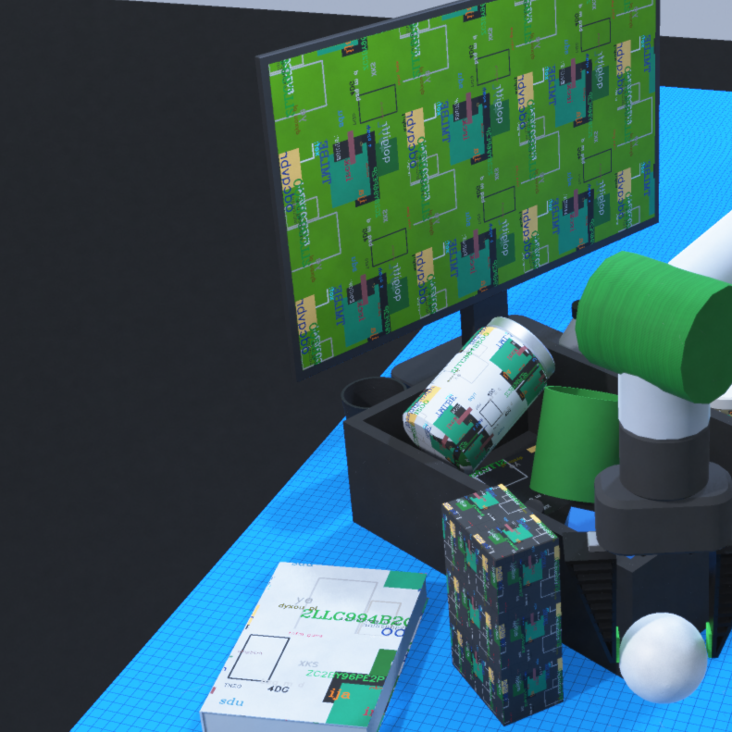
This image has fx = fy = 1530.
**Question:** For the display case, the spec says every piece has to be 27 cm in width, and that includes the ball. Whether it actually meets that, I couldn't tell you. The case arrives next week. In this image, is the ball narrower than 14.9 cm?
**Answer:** Yep.

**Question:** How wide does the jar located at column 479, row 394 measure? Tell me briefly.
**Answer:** Maybe 8.6 cm.

